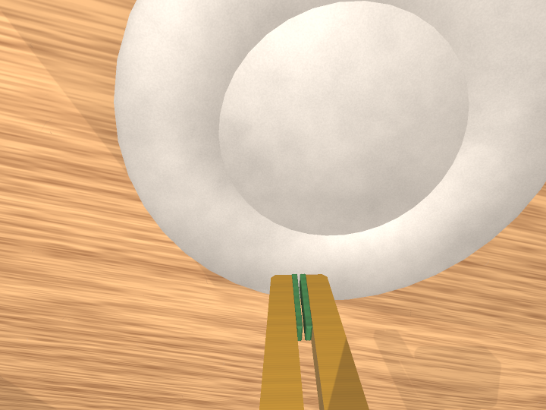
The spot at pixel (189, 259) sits 25 centimeters from the camera.
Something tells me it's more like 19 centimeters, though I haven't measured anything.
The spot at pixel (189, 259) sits 25 centimeters from the camera.
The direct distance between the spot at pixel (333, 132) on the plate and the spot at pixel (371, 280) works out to 11 centimeters.
